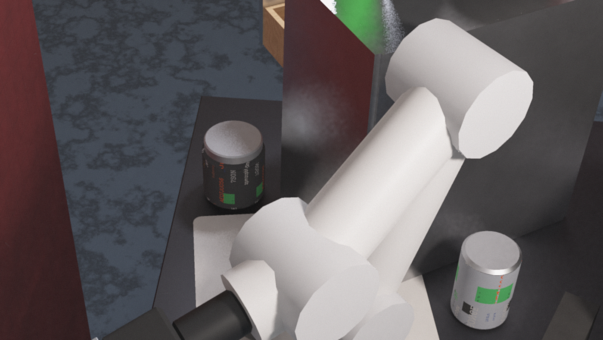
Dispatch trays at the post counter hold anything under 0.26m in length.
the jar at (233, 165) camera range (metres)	1.33
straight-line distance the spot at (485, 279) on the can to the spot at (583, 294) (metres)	0.19
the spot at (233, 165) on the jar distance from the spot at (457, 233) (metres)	0.32
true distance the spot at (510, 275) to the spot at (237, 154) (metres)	0.4
